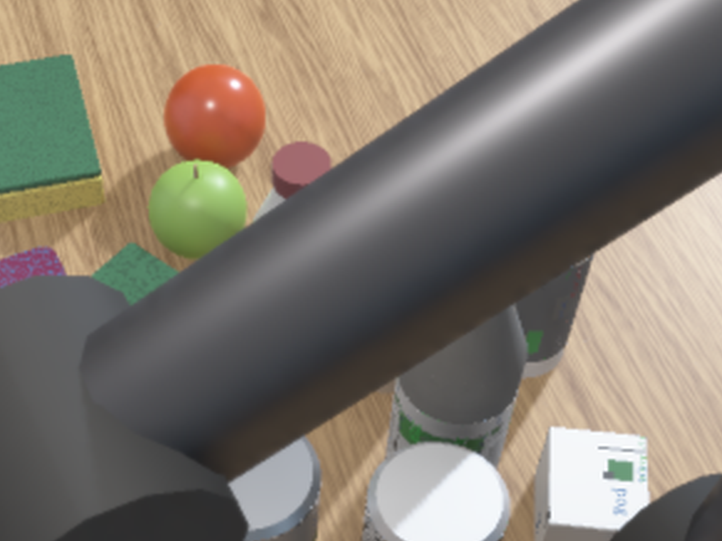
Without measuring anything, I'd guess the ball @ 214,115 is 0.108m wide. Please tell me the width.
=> around 0.063m
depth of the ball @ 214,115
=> around 0.867m
